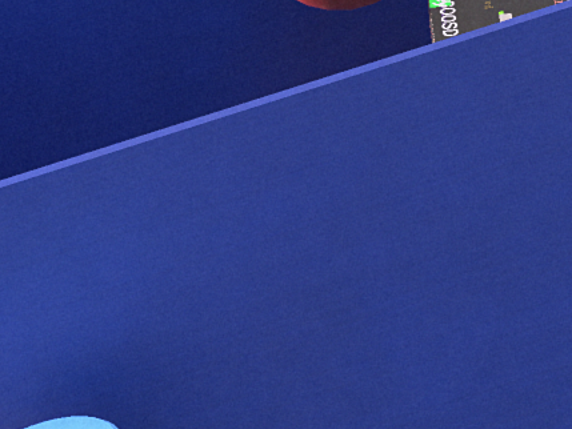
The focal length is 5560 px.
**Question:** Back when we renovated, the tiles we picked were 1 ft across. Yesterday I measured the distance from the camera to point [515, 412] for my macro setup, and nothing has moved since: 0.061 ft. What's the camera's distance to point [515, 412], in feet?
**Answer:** I think there's been a mix-up: it looks like 7.5 ft, not 0.061 ft.

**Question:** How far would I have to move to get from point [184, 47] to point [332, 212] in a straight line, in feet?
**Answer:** around 1 ft

